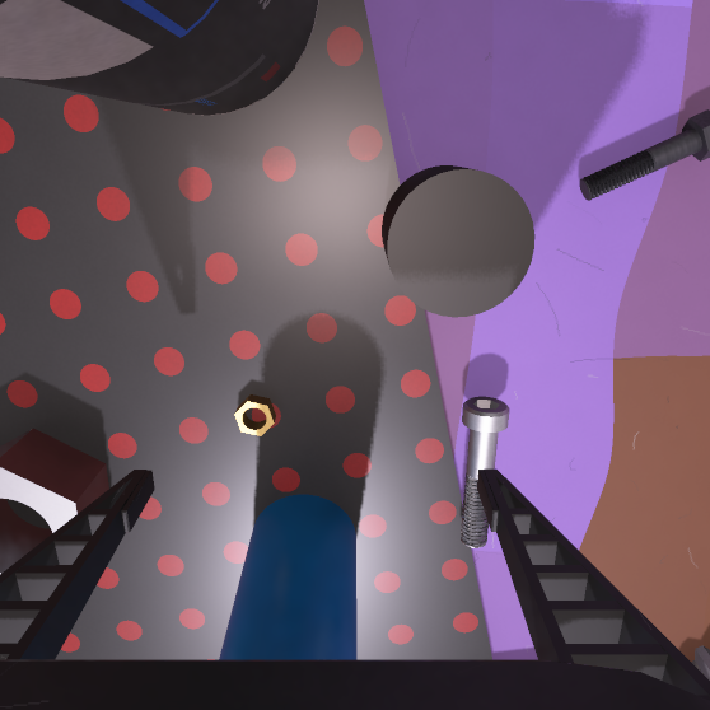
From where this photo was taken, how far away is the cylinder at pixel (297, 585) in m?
Roughly 0.139 metres from the viewpoint.
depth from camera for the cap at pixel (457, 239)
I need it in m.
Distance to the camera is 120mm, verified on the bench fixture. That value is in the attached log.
The depth is 0.12 metres.
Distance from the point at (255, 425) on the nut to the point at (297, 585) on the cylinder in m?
It comes to 0.044 metres.
